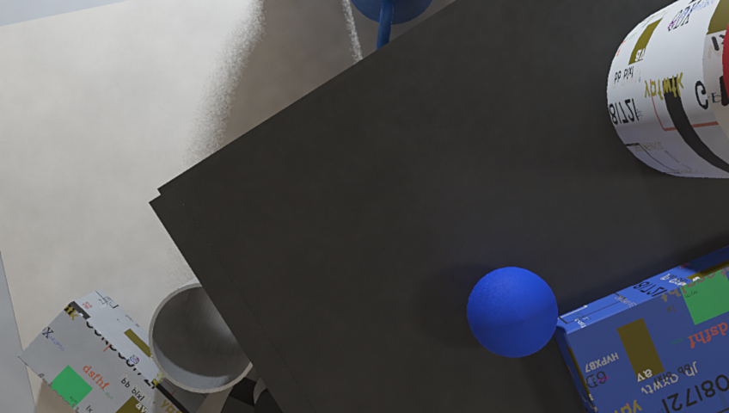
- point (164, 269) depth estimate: 0.65 m
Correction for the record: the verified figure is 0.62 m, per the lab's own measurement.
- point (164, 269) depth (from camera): 0.62 m
